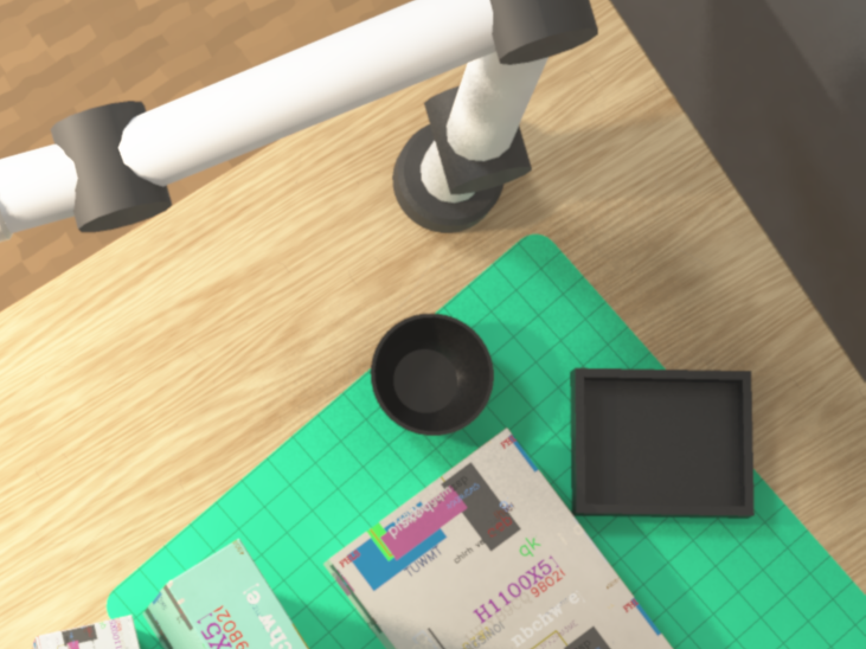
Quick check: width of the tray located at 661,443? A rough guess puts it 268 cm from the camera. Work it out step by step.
Depth ≈ 245.5 cm
Edge pixels: (571, 443), (752, 443)
Size in the image = 752 - 571 = 181 px
Focal length ≈ 3400 px
Real size = depth * size in the image / focal length = 245.5 * 181 / 3400 = 13.1 cm
